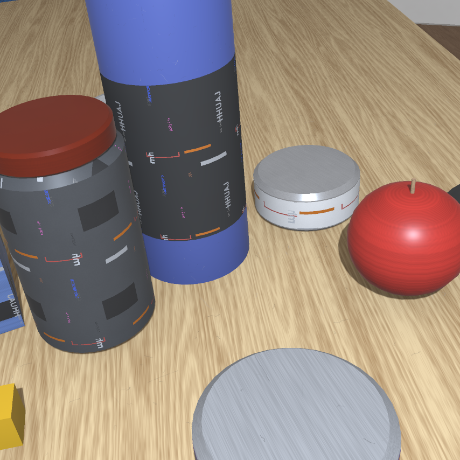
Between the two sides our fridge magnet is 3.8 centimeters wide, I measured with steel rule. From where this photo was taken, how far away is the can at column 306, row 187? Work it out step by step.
True size ≈ 8.1 cm
Edges: (254, 187), (359, 187)
Apparent size = 359 − 254 = 105 px
Focal length ≈ 630 px
Depth = focal length × true size ÷ apparent size = 630 × 8.1 ÷ 105 = 48.6 cm
